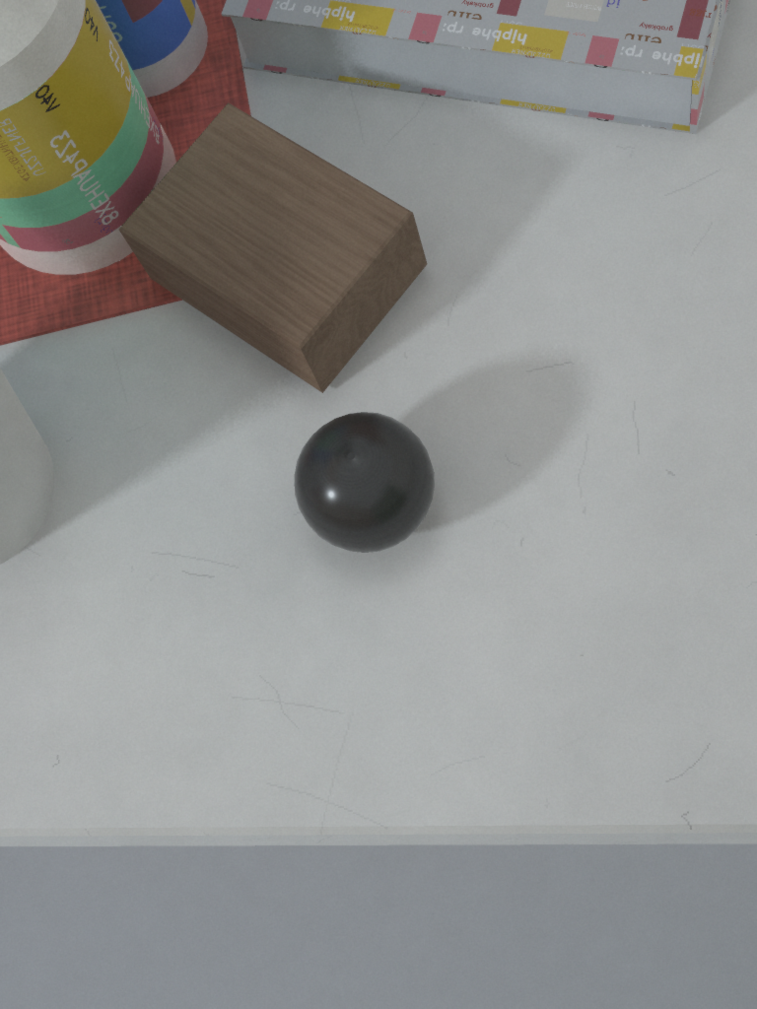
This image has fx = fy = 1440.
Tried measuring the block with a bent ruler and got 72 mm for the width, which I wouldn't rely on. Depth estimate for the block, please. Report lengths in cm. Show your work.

Physical span ≈ 7.9 cm
Edges: (170, 170), (385, 314)
Apparent span = sqrt((385 - 170)^2 + (314 - 170)^2) = 259 px
Depth = focal length * physical span / apparent span = 1440 * 7.9 / 259 = 43.9 cm
